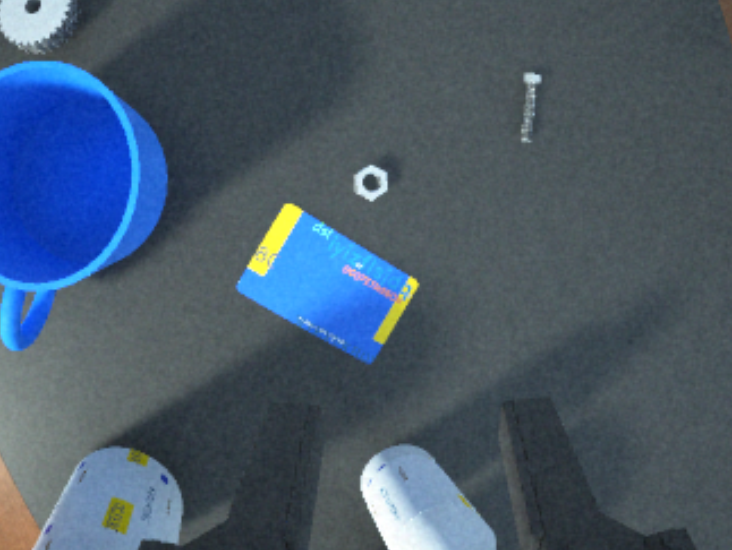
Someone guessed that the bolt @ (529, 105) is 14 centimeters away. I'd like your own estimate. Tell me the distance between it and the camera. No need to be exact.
31 centimeters
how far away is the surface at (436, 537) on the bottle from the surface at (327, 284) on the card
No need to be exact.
14 centimeters
